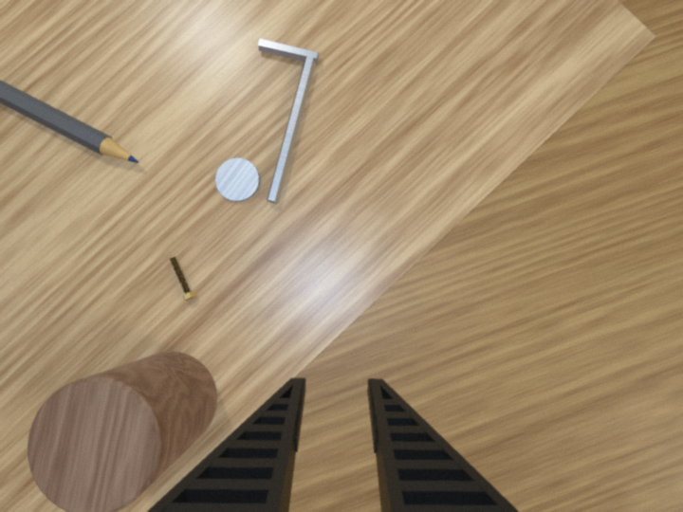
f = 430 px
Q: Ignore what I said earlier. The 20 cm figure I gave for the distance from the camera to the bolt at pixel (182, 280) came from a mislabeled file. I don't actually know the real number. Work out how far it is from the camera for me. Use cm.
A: 18.7 cm.
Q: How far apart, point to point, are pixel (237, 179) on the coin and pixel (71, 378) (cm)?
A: 11.4 cm.
